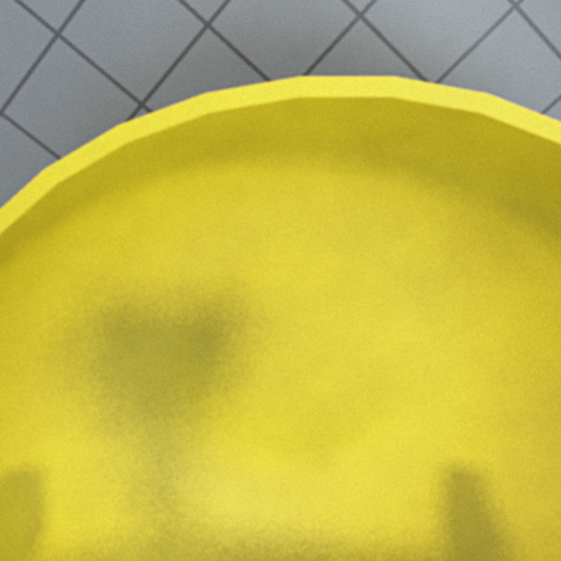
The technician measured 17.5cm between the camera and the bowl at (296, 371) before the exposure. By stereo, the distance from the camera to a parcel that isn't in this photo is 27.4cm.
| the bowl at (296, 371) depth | 17.5cm |
